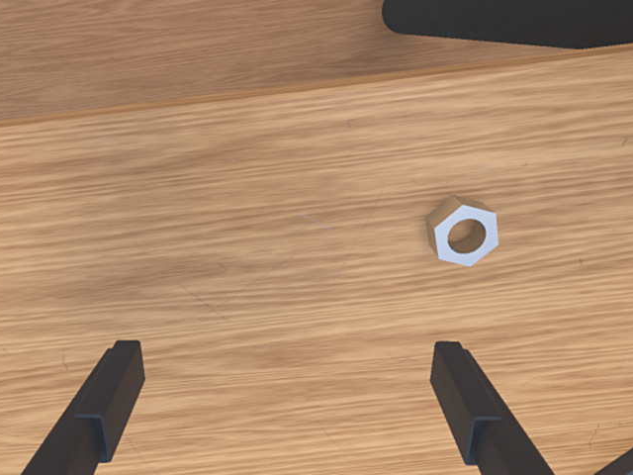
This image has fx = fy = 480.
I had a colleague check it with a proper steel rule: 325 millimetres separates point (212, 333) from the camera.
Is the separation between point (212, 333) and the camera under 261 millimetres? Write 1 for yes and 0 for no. 0
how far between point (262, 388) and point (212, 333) 58 millimetres
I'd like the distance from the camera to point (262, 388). 347 millimetres
